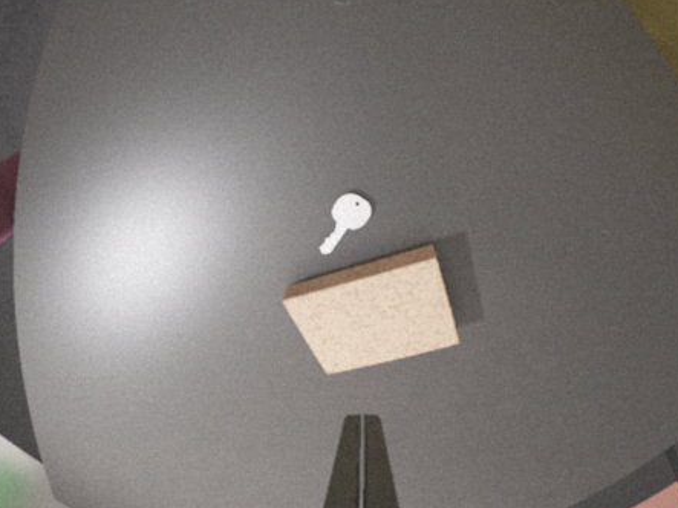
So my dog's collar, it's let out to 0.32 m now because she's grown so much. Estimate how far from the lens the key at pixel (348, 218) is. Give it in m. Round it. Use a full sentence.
The depth of the key at pixel (348, 218) is 0.29 m.
